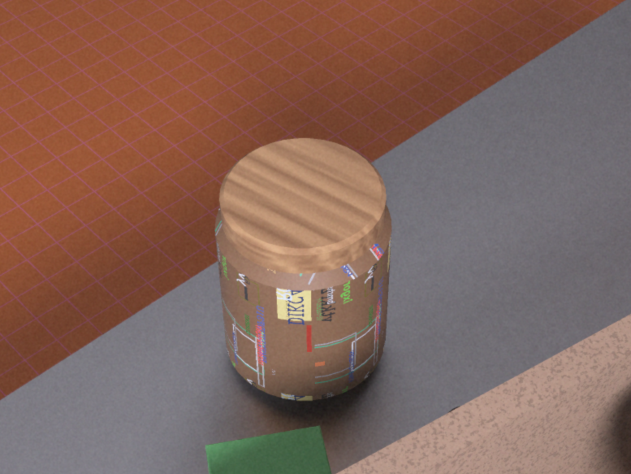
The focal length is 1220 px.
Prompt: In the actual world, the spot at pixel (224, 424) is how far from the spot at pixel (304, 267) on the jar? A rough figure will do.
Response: approx. 10 cm

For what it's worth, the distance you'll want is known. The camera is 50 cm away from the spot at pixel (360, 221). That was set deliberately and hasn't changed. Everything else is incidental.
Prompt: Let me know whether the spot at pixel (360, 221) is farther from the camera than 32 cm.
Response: yep

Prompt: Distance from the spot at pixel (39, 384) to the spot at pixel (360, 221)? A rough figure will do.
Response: approx. 18 cm

